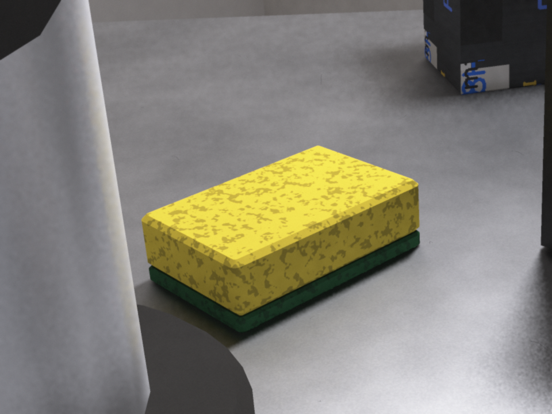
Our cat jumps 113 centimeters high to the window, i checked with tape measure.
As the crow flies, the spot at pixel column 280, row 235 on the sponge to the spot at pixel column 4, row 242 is 16 centimeters.
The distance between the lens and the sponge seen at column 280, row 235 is 36 centimeters.
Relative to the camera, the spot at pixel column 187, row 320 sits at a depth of 36 centimeters.
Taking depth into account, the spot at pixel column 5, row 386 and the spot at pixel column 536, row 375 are 17 centimeters apart.
